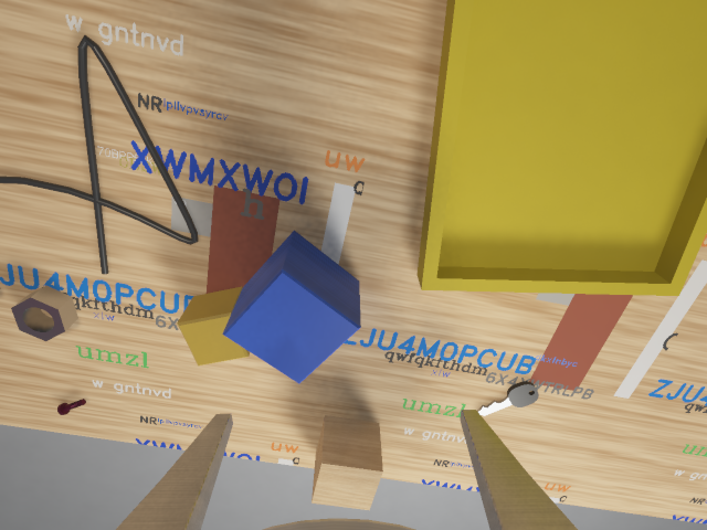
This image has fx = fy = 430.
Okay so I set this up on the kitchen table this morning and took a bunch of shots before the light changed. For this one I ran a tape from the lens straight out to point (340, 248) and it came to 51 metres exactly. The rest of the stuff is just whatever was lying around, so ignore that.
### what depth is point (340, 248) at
51 metres can't be right. It looks like about 0.238 metres.

